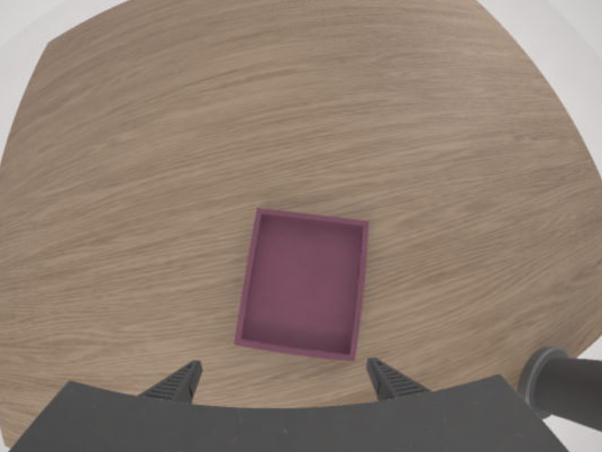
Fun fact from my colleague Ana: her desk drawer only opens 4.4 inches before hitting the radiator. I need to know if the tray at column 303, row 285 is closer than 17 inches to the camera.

Yes

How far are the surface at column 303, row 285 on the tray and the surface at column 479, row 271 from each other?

Approximately 8 inches

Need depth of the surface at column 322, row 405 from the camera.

Approximately 10 inches

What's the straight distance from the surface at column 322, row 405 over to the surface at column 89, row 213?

Approximately 14 inches

